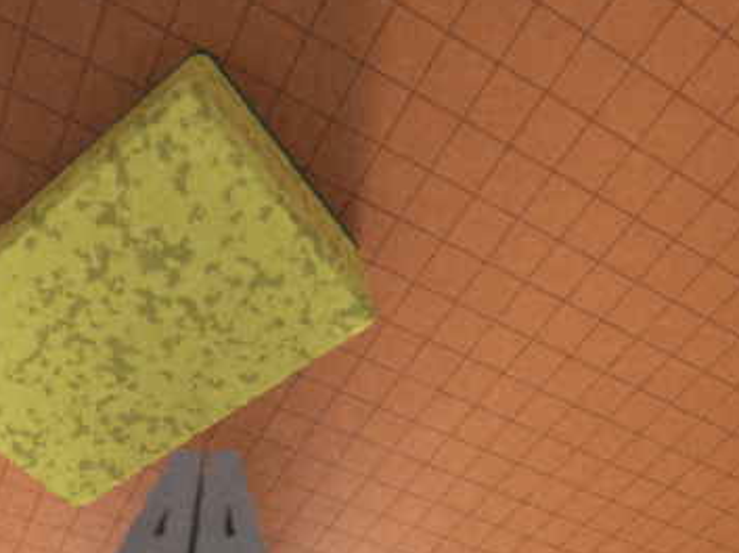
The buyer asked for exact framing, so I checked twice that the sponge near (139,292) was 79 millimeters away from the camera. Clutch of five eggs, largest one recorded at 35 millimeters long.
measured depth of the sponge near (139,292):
79 millimeters
